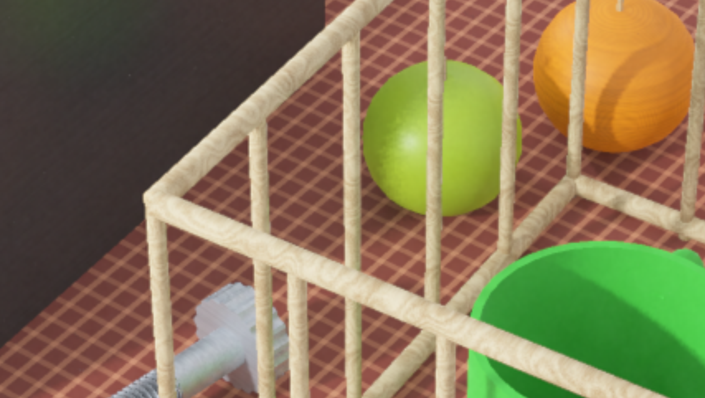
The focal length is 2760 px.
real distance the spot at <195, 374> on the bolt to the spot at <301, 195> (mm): 135
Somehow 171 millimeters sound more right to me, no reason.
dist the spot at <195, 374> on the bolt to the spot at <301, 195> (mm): 135
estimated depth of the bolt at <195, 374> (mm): 969
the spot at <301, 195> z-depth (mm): 1084
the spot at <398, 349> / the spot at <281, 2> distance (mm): 168
